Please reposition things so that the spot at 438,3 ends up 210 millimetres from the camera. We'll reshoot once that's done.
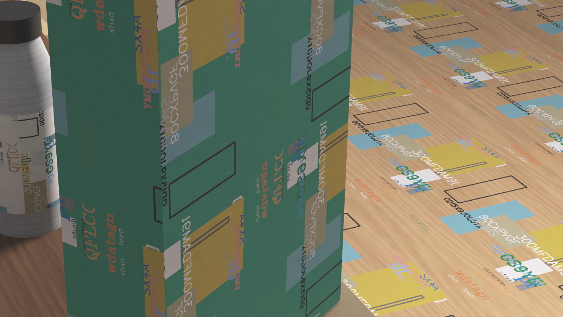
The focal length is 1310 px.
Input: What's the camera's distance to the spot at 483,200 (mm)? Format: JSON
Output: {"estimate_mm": 2449}
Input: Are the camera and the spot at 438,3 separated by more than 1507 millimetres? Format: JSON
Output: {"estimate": true}
